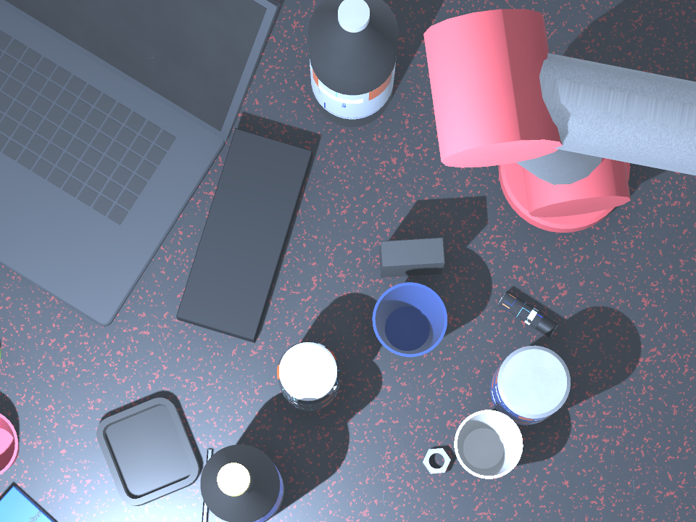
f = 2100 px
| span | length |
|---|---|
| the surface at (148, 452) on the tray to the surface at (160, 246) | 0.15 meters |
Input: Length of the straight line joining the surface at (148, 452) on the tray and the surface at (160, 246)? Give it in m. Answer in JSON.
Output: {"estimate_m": 0.15}
